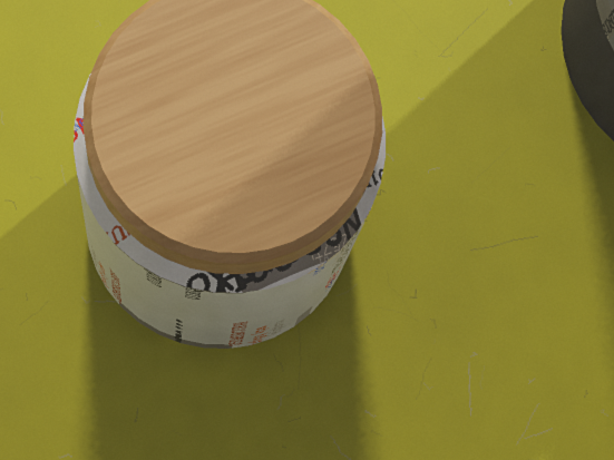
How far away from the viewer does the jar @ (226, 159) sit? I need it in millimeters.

The depth is 393 mm.

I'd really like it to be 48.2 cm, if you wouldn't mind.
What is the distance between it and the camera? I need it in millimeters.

The jar @ (226, 159) sits about 393 mm away.

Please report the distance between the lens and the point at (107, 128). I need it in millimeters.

392 mm from the camera.

